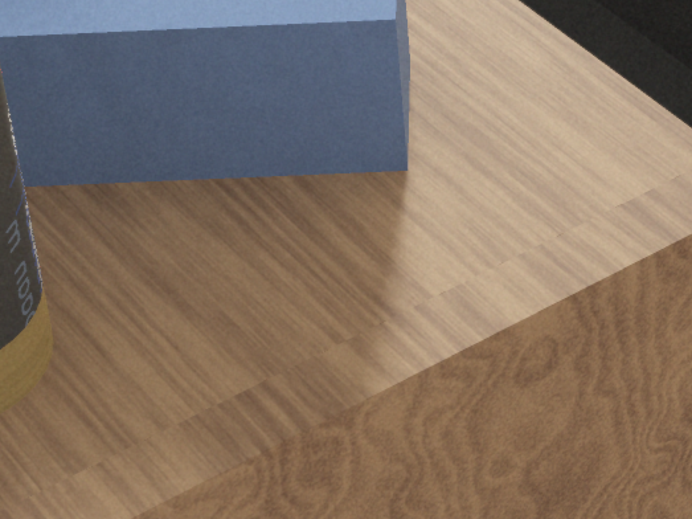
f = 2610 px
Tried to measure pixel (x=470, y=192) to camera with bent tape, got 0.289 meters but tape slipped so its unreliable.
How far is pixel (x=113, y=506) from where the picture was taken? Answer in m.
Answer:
0.491 meters
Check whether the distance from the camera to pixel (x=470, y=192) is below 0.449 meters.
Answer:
no
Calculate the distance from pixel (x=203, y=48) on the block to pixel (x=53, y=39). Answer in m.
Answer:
0.031 meters
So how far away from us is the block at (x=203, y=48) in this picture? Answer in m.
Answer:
0.545 meters
